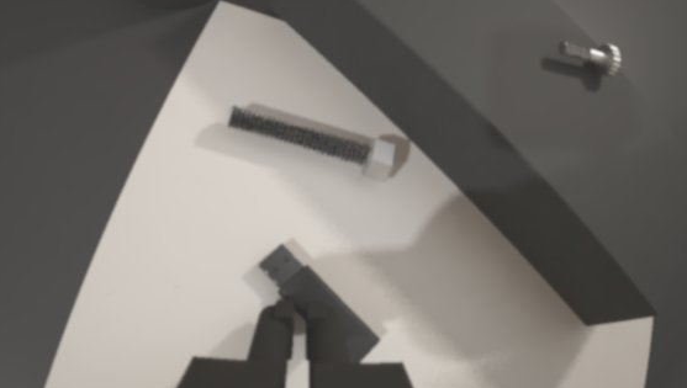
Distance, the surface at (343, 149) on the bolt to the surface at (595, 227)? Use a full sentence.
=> The distance from the surface at (343, 149) on the bolt to the surface at (595, 227) is 103 millimeters.
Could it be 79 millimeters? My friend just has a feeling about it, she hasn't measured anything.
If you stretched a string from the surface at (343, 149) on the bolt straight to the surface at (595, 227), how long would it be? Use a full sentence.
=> Taking depth into account, the surface at (343, 149) on the bolt and the surface at (595, 227) are 103 millimeters apart.
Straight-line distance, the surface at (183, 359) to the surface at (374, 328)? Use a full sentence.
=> A string stretched from the surface at (183, 359) to the surface at (374, 328) would measure 72 millimeters.
